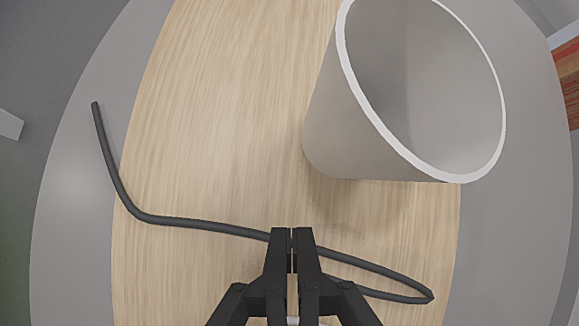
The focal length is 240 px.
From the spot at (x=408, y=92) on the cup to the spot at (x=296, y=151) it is 4 inches.
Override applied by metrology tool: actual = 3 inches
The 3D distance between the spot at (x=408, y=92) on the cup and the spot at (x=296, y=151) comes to 3 inches.
